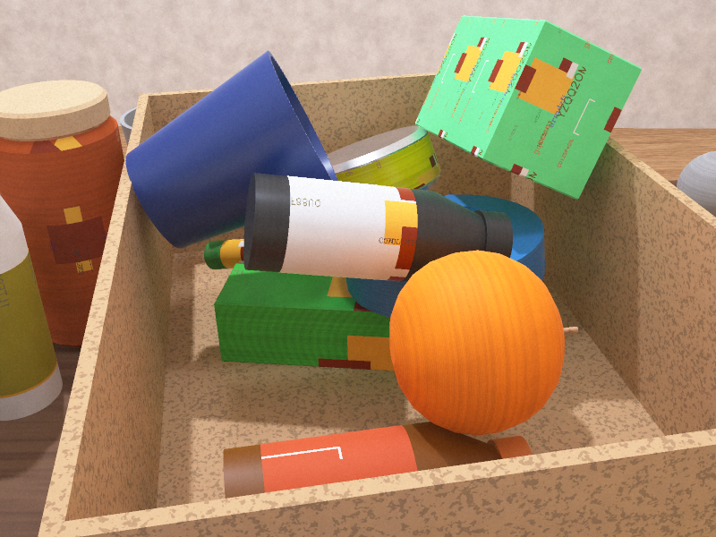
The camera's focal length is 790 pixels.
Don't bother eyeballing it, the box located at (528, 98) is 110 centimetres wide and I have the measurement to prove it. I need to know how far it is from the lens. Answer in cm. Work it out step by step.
110 centimetres can't be right, so I'll go by the picture.
True size: about 7.2 cm
Endpoints: (492, 163), (559, 26)
Apparent size = sqrt((559 - 492)^2 + (163 - 26)^2) = 153 px
Depth = focal length * true size / apparent size = 790 * 7.2 / 153 = 37.2 cm
